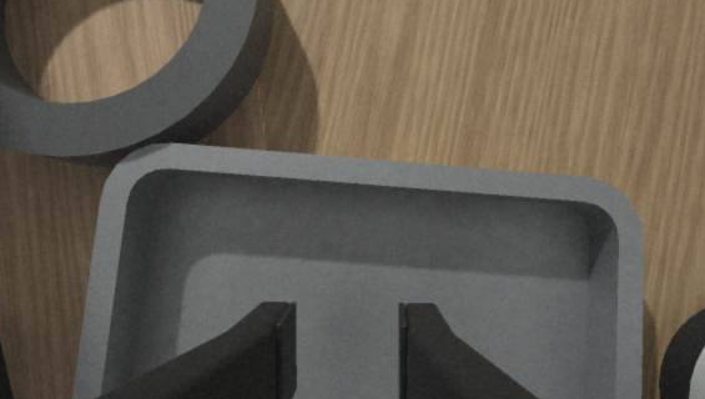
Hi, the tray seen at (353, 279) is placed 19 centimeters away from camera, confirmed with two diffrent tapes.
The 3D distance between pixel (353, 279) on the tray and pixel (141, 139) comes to 9 centimeters.
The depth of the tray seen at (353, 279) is 19 centimeters.
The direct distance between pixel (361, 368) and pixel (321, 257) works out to 5 centimeters.
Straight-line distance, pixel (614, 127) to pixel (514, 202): 6 centimeters.
